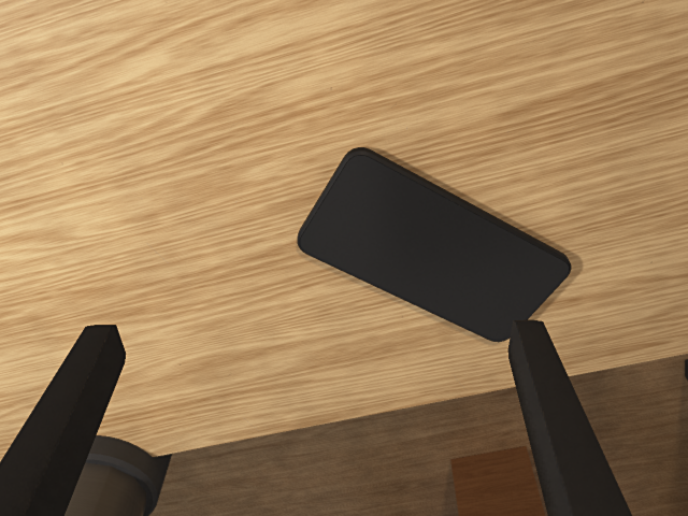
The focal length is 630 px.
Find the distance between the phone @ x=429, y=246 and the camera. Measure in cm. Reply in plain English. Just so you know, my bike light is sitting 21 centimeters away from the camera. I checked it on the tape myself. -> About 38 centimeters from the camera.
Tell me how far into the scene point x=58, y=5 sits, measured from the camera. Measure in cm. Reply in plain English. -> Around 31 centimeters.
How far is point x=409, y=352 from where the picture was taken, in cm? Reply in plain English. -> That's 43 centimeters.
